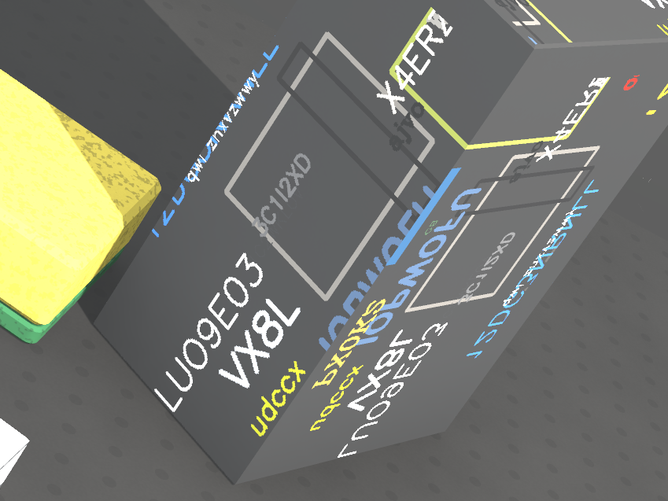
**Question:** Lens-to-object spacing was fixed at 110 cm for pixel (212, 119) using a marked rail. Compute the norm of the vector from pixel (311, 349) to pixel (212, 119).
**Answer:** Straight line: 24.4 cm.

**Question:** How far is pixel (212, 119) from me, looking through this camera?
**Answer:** 110 cm.

